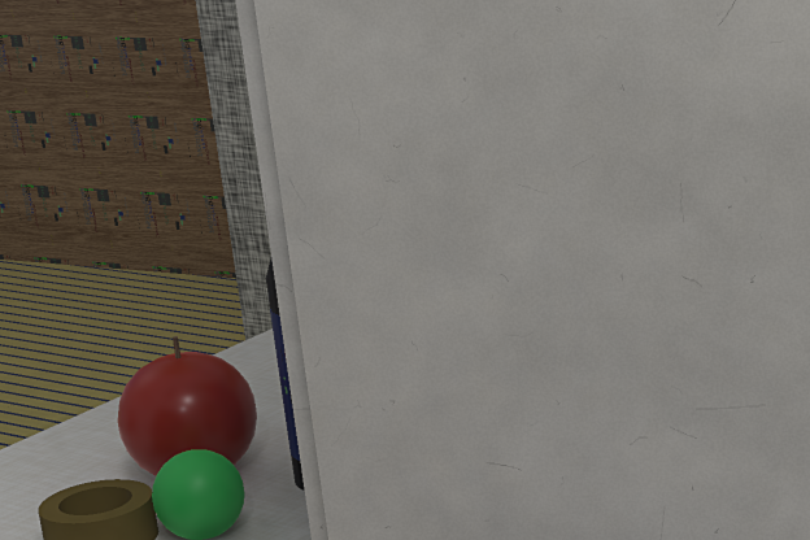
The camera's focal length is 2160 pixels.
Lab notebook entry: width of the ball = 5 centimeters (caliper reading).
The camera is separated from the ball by 120 centimeters.
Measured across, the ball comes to 5 centimeters.
